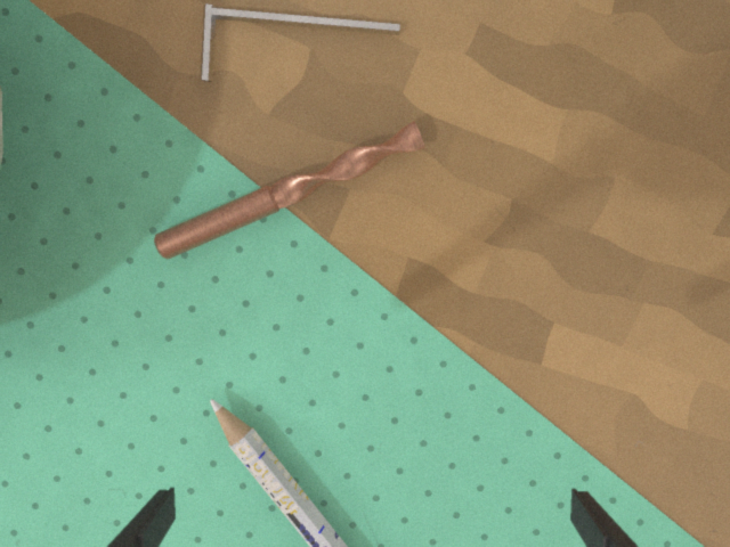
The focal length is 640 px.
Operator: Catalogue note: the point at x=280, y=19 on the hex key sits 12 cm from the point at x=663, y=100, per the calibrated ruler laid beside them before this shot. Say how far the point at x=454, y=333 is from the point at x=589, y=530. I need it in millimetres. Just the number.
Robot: 89
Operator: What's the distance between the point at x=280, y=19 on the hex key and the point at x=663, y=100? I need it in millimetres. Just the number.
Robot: 120
